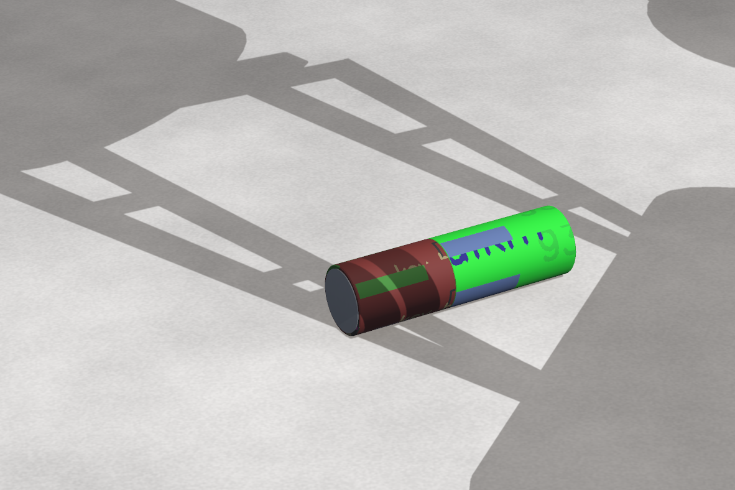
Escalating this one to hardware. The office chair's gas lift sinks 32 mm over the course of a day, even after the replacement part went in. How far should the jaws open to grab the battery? 14 mm
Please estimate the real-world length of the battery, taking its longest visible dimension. 52 mm
